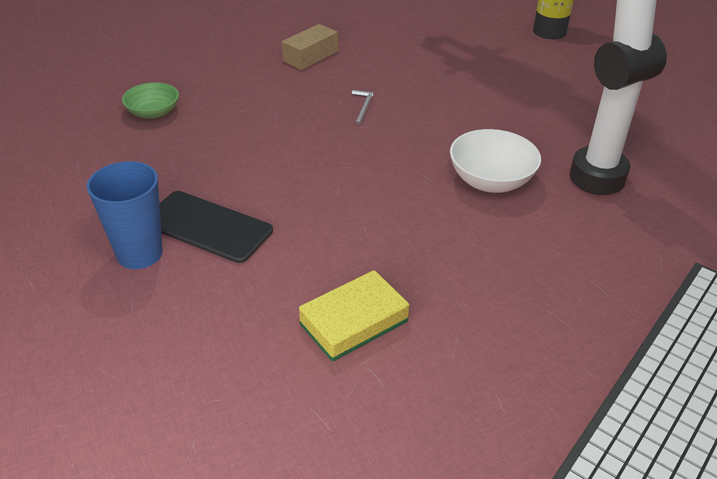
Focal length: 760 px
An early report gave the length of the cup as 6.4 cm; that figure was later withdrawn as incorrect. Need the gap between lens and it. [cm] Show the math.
Physical size ≈ 12.3 cm
Edges: (114, 163), (156, 261)
Apparent size = sqrt((156 - 114)^2 + (261 - 163)^2) = 107 px
Depth = focal length * physical size / apparent size = 760 * 12.3 / 107 = 87.4 cm
